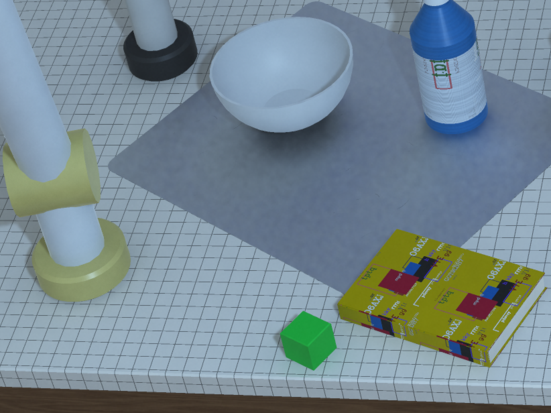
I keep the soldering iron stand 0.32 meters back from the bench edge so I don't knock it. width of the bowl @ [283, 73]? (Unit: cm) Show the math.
Distance from the camera ~ 241.7 cm
Edge pixels: (210, 80), (351, 69)
Span in the image = sqrt((351 - 210)**2 + (80 - 69)**2) = 141 px
Focal length ~ 2180 px
Real span = distance from the camera * span in the image / focal length = 241.7 * 141 / 2180 = 15.6 cm
